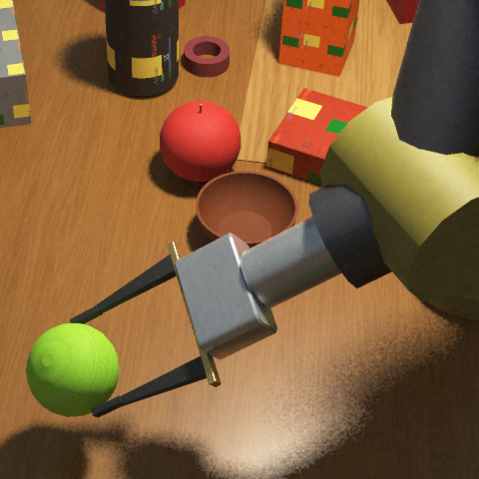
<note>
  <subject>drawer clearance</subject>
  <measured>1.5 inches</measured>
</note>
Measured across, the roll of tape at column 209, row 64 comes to 2 inches.
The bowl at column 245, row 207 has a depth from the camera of 44.7 inches.
